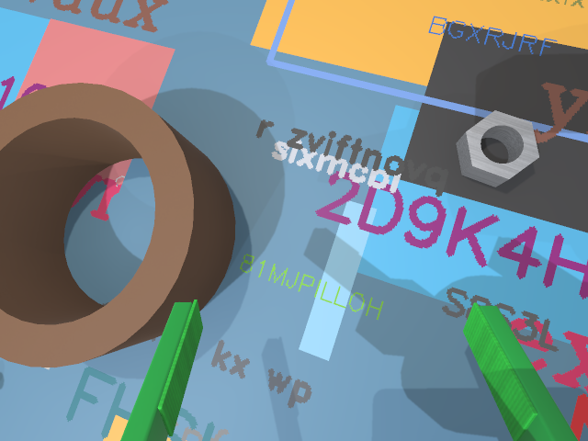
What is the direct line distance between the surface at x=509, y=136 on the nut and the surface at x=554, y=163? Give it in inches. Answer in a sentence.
The distance is about 0.9 inches.
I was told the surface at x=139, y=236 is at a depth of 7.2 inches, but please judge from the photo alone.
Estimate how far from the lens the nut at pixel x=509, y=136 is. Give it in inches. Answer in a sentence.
The camera is 6 inches from the nut at pixel x=509, y=136.
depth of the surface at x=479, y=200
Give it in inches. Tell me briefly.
Looks like 6.2 inches.
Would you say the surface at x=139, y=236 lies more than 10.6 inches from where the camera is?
No.
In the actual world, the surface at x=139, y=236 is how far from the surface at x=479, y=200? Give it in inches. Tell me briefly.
6.3 inches
